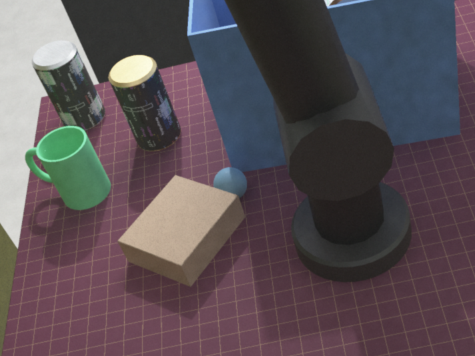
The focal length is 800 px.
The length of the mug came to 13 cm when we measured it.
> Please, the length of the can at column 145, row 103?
15.5 cm
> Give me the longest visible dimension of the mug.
13 cm
